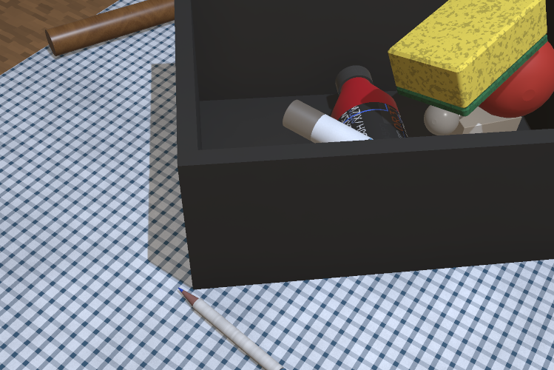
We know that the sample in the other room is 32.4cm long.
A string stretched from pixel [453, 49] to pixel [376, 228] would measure 12.3cm.
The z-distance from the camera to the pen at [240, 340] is 40.6cm.
